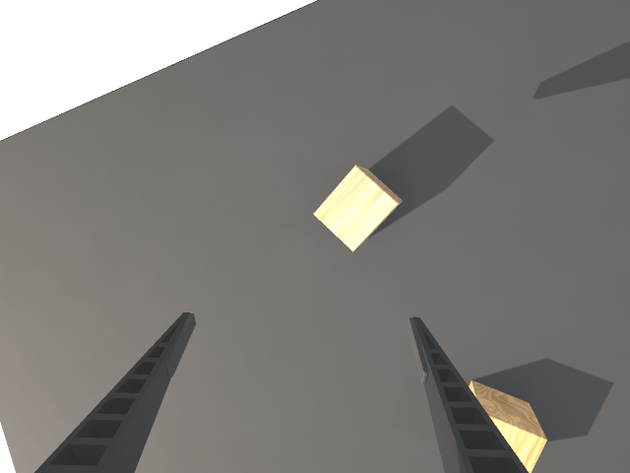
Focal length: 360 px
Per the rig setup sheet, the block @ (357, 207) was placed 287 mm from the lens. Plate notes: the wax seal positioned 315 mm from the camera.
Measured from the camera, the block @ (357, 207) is 287 mm away.
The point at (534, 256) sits 317 mm from the camera.
